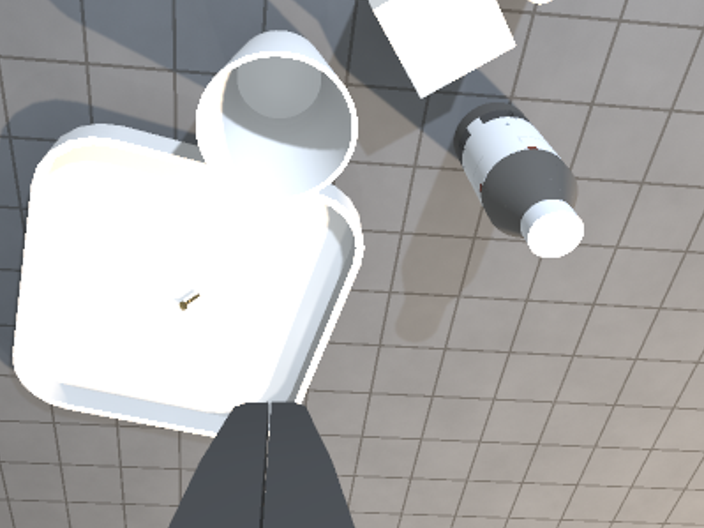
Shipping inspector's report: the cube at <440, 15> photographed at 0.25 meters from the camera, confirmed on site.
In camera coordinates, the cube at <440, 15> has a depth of 0.25 meters.
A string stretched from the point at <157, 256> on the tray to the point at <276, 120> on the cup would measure 0.106 meters.
